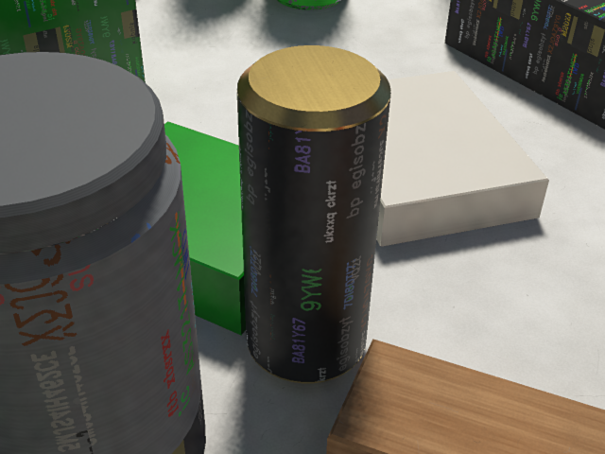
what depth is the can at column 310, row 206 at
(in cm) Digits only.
28.1
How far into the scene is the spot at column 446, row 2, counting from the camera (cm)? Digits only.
64
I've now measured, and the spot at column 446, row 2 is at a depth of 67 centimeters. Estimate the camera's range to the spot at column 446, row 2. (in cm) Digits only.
67
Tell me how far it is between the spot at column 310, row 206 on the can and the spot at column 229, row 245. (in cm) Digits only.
9.1
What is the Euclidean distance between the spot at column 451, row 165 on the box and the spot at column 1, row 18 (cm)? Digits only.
26.7
